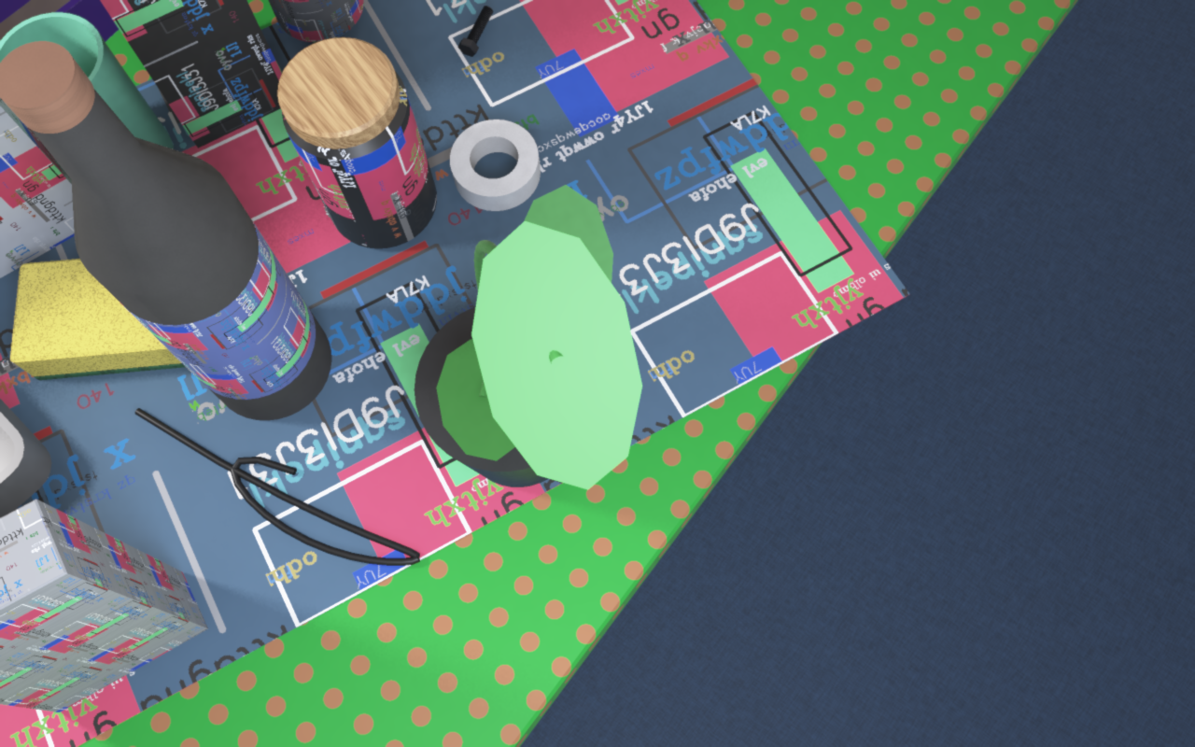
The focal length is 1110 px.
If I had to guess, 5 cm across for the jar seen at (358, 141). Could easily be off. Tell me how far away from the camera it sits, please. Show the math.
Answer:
Actual size ≈ 6.8 cm
Edge pixels: (306, 169), (413, 116)
Size in the image = √((413 − 306)² + (169 − 116)²) = 119 px
Depth = focal length × actual size ÷ size in the image = 1110 × 6.8 ÷ 119 = 63.4 cm
